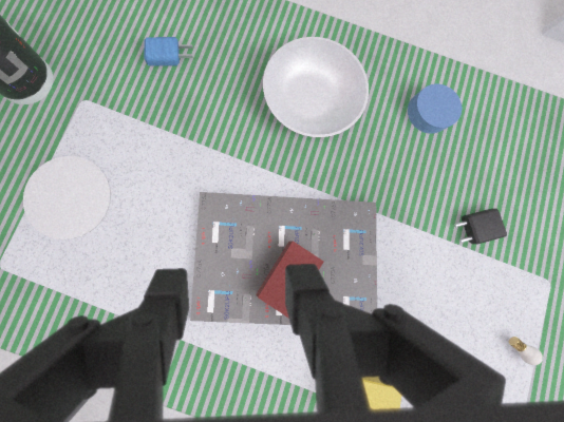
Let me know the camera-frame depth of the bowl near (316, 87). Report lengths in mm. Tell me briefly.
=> Depth: 446 mm.
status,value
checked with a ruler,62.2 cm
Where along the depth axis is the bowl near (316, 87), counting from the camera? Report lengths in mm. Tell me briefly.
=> From what you told me, 622 mm.
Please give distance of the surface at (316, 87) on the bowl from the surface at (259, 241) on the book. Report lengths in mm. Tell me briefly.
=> 293 mm
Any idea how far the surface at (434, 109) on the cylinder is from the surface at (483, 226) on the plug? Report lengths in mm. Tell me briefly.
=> Straight line: 213 mm.
